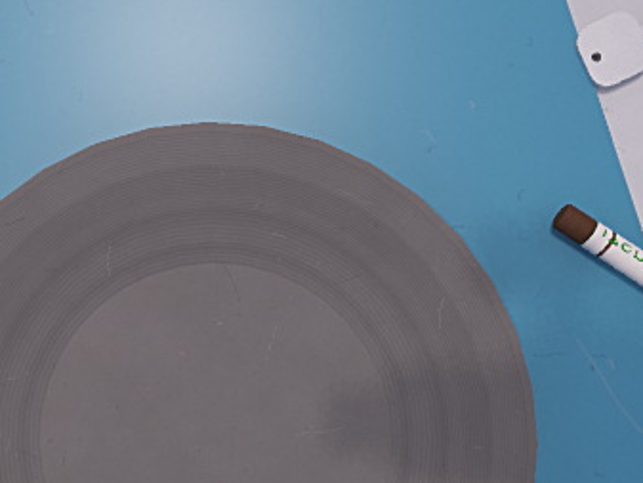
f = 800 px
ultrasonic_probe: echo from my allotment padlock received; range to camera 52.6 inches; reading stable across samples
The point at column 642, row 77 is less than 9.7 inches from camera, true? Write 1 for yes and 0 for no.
0
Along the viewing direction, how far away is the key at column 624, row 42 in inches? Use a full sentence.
Along the camera's viewing axis, the key at column 624, row 42 is 13.5 inches out.
